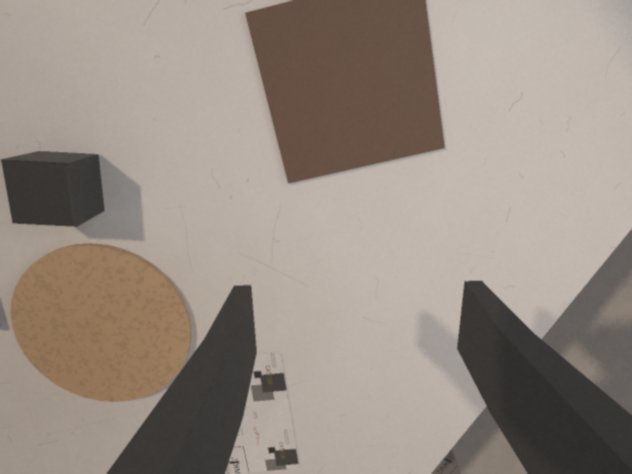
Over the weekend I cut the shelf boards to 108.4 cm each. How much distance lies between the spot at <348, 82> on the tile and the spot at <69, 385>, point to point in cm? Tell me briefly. They're about 22.8 cm apart.
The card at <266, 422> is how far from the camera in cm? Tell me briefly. Around 26.1 cm.
